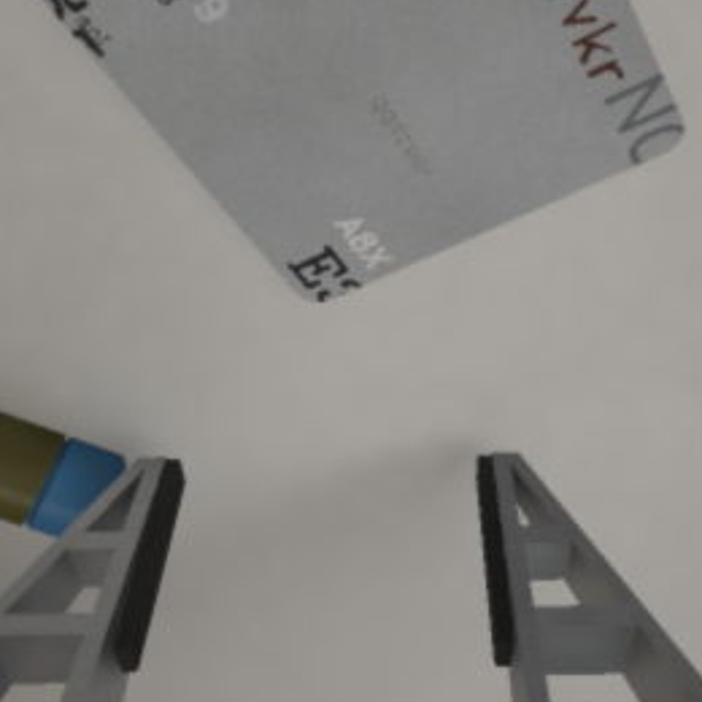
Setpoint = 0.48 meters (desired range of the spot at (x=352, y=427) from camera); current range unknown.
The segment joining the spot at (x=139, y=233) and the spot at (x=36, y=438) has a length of 0.04 meters.
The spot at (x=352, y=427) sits 0.13 meters from the camera.
